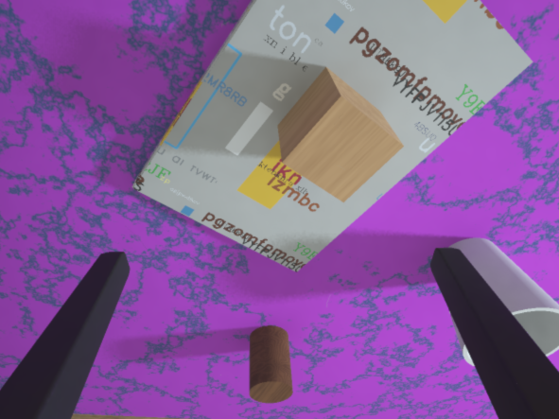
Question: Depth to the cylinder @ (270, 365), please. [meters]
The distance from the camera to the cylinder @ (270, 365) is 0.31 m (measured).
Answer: 0.31 m

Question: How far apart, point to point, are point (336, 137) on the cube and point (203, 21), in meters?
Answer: 0.09 m

